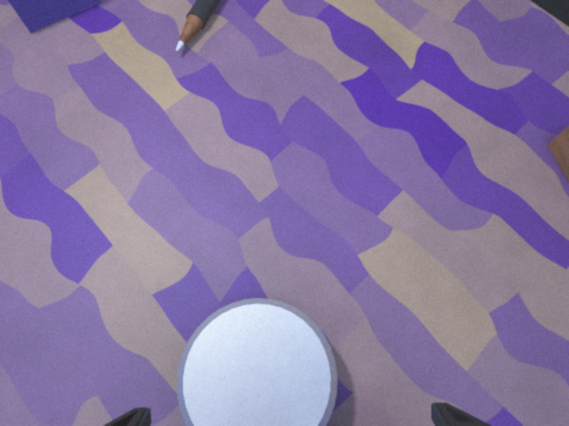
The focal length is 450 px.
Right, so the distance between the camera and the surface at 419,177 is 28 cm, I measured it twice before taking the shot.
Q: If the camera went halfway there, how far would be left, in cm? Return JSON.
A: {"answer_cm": 14}
